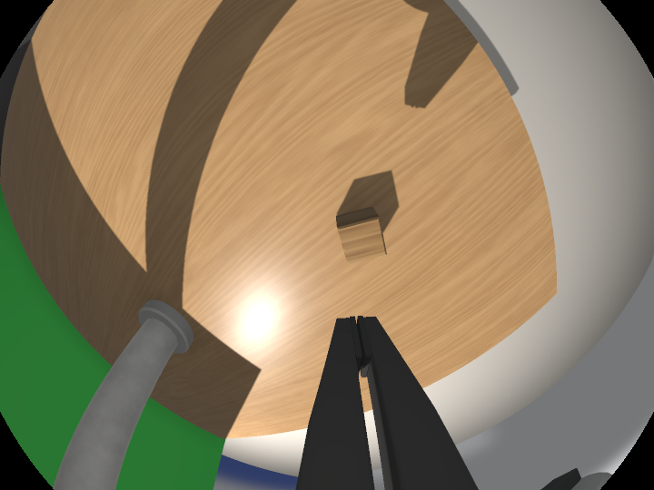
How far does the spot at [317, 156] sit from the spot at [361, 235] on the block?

7.3 cm.

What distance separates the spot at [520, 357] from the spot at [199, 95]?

237.1 cm.

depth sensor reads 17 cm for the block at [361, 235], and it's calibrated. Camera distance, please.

17 cm.

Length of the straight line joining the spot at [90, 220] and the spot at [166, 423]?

59.8 cm.

